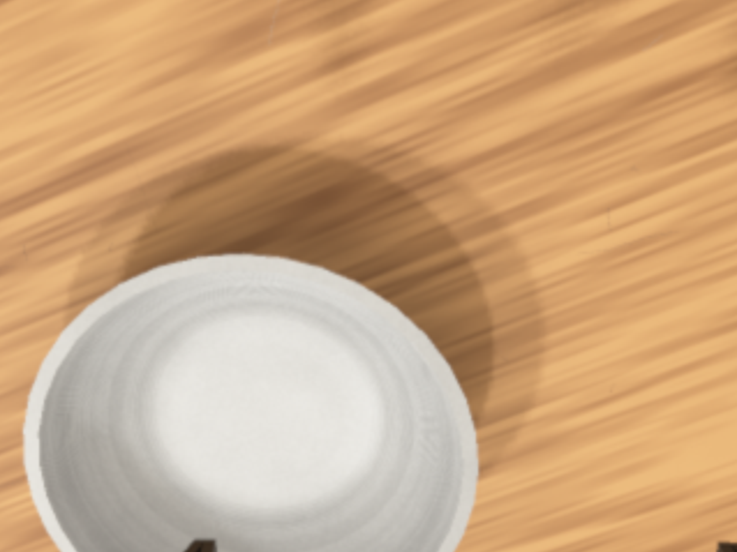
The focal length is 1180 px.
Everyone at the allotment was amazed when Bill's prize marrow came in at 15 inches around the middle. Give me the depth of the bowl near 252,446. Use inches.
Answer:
10.3 inches.
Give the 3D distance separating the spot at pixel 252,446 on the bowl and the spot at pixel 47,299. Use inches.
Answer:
2.2 inches.
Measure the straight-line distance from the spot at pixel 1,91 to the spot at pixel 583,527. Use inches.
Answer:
6.2 inches.
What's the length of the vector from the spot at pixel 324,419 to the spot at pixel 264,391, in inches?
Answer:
0.6 inches.
